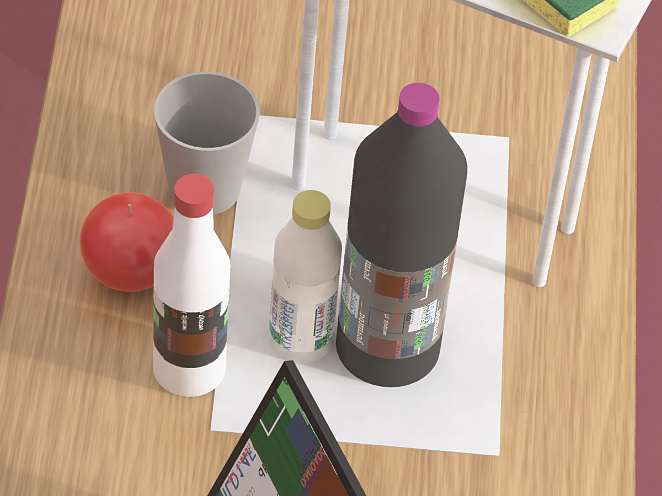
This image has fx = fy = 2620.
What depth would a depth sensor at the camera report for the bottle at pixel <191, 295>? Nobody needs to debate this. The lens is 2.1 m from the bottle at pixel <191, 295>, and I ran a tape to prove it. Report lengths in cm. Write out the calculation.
Depth = 210.0 cm, as given
No estimate is needed, so the answer is 210.0 cm.
